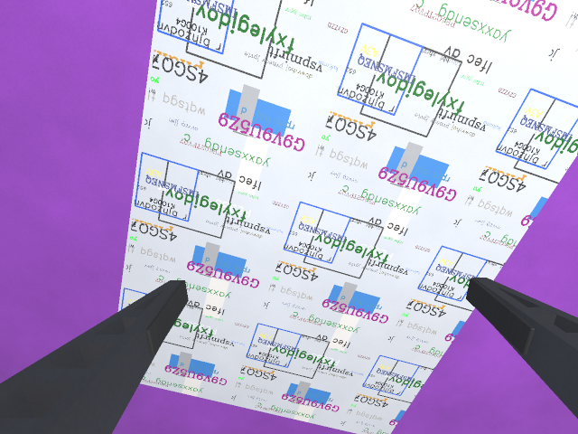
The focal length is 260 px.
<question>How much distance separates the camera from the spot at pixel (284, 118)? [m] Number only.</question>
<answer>0.127</answer>
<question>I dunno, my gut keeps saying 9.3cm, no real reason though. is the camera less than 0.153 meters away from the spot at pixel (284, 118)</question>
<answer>yes</answer>
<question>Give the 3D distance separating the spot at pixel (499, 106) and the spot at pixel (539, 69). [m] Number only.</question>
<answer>0.021</answer>
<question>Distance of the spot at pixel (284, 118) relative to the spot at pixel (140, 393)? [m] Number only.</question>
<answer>0.213</answer>
